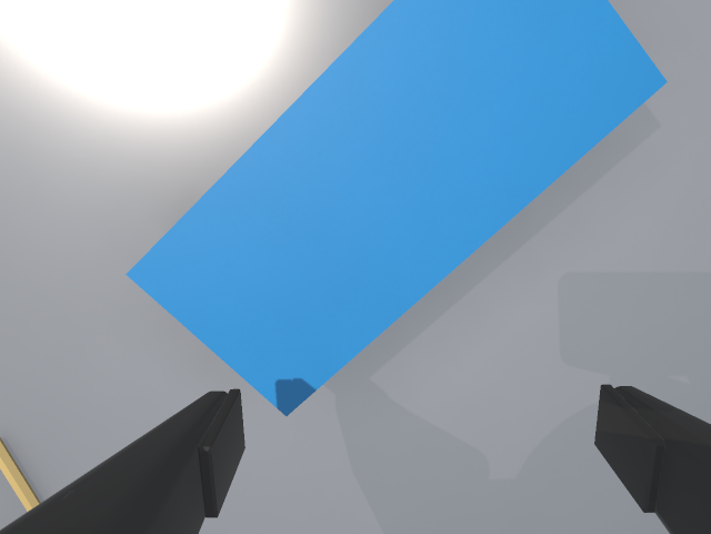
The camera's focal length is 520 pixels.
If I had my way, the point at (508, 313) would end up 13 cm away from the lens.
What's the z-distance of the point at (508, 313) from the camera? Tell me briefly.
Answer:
It's 16.3 cm away.
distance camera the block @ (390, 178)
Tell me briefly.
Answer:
Approximately 12.1 cm.
